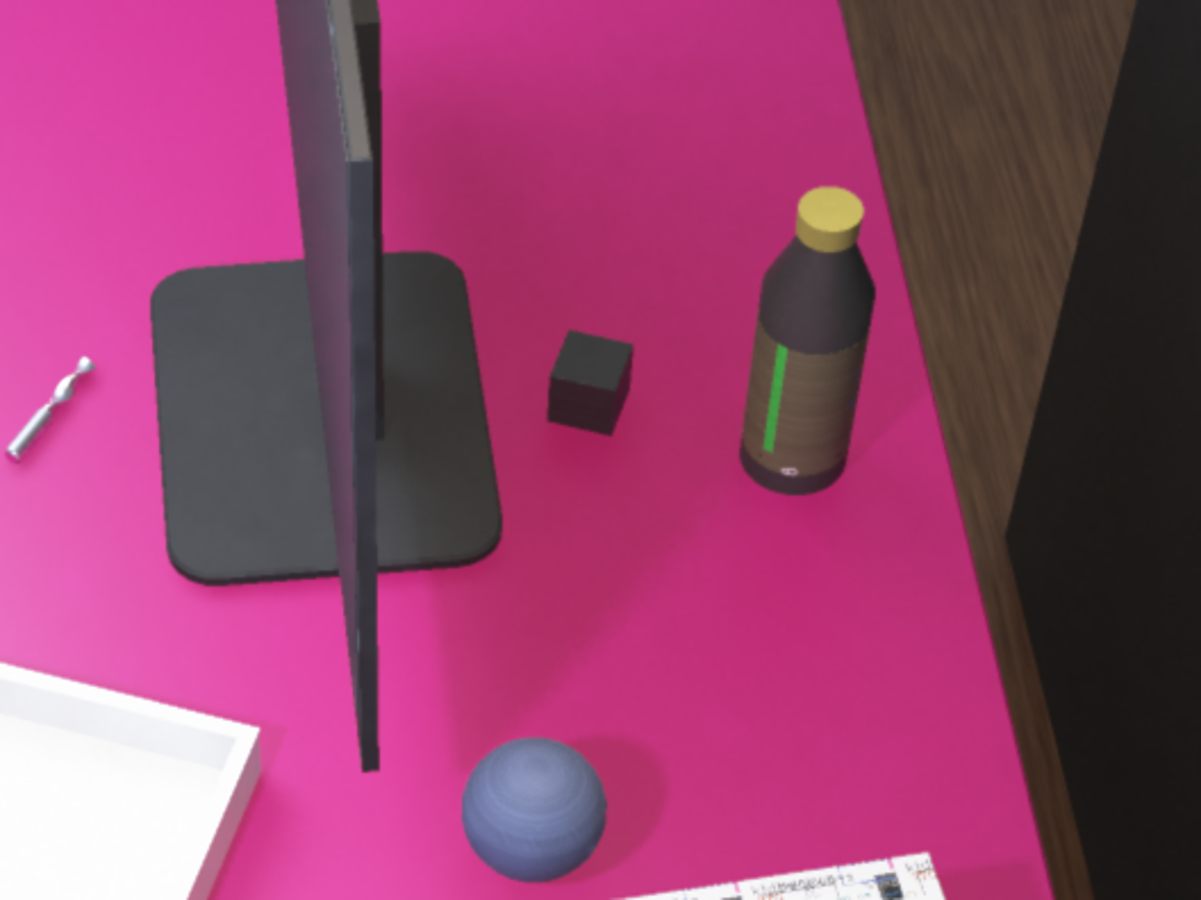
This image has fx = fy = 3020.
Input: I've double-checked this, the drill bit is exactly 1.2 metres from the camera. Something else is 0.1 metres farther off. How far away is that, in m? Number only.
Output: 1.3
